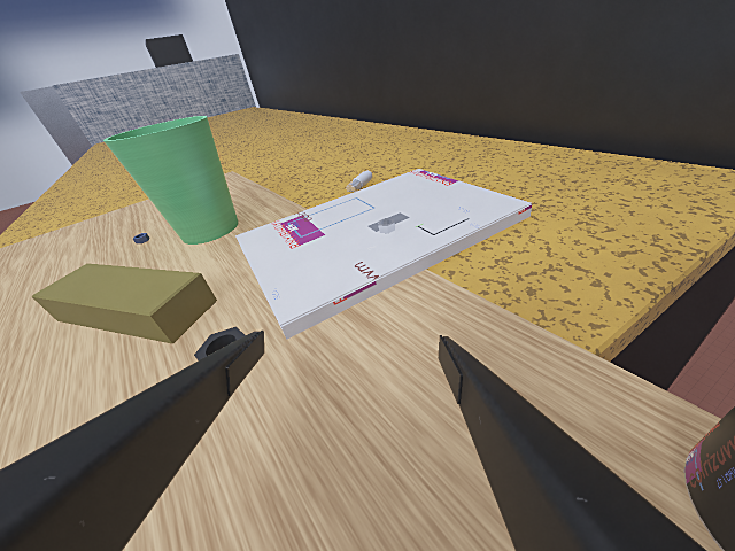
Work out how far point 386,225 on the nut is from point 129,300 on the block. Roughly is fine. Approx. 18 cm.
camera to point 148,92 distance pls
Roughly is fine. Approx. 127 cm.
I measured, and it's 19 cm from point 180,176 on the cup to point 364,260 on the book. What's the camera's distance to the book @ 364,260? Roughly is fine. Approx. 22 cm.
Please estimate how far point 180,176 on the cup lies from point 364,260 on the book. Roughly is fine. 19 cm.
